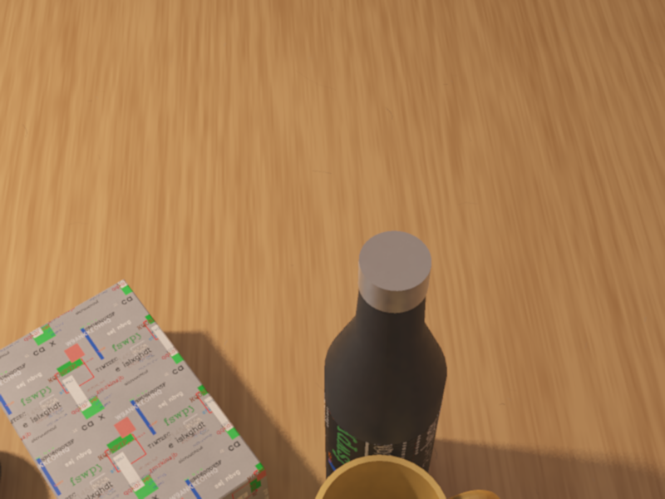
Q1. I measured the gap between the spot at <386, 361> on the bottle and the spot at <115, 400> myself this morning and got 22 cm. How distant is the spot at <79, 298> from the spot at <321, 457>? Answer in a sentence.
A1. A string stretched from the spot at <321, 457> to the spot at <79, 298> would measure 23.5 cm.

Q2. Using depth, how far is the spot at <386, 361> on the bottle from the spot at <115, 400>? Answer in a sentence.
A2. The straight-line distance between the spot at <386, 361> on the bottle and the spot at <115, 400> is 22 cm.

